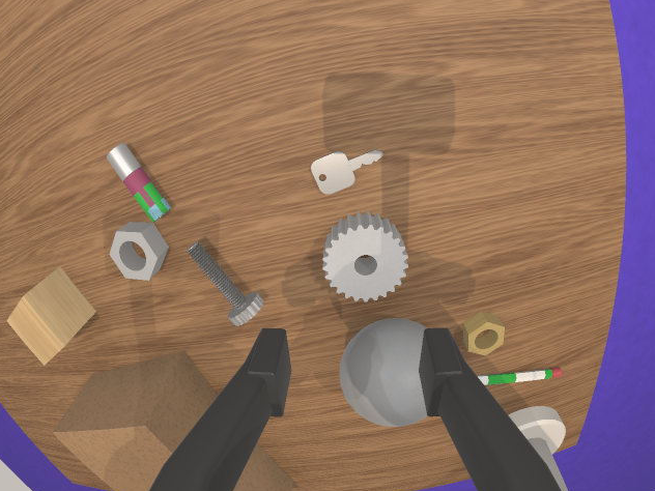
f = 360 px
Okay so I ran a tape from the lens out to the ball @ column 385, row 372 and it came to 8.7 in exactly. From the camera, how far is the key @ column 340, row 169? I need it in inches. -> Approx. 9.4 in.
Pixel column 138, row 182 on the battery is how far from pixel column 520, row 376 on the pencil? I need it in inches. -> Approx. 14.5 in.
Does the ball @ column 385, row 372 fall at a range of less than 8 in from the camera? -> No.
